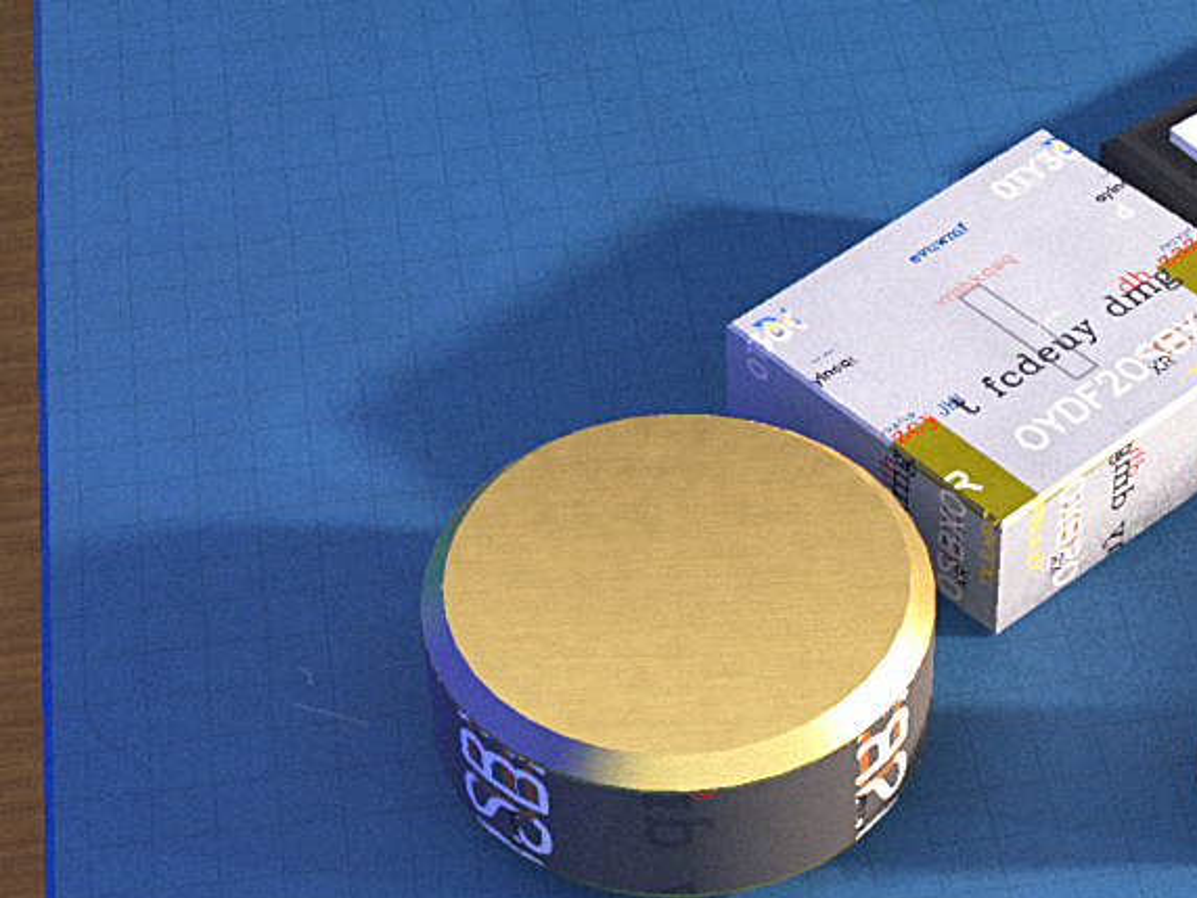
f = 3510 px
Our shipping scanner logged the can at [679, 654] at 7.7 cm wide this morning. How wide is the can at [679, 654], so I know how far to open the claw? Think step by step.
Physical size = 7.7 cm, as given
No estimate is needed, so the answer is 7.7 cm.
